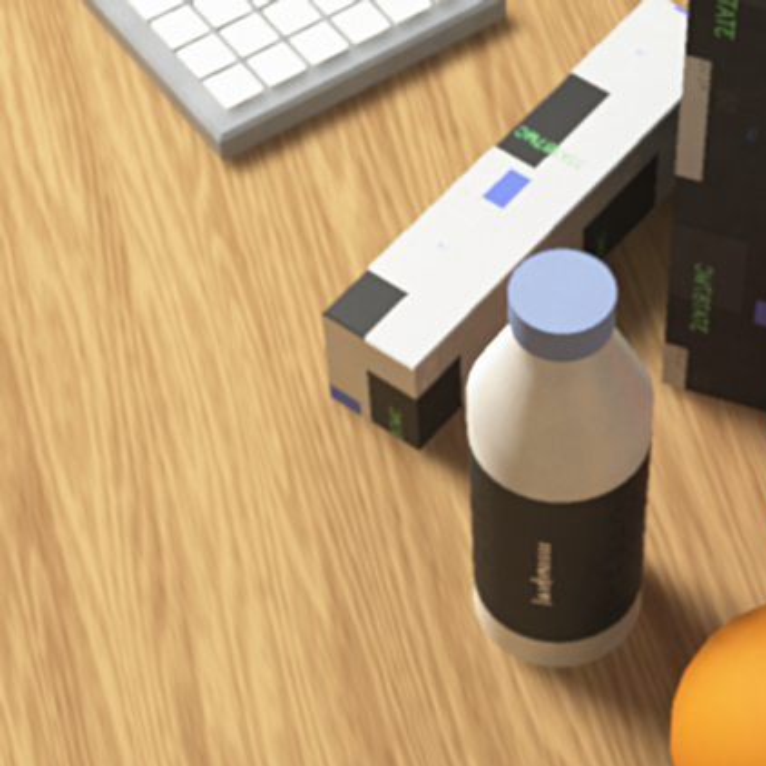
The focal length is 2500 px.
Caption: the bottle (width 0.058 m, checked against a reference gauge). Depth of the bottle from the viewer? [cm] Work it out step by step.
True span = 5.8 cm (given)
Endpoints: (469, 459), (648, 459)
Span in the image = 648 - 469 = 179 px
Depth = focal length * true span / span in the image = 2500 * 5.8 / 179 = 81.0 cm
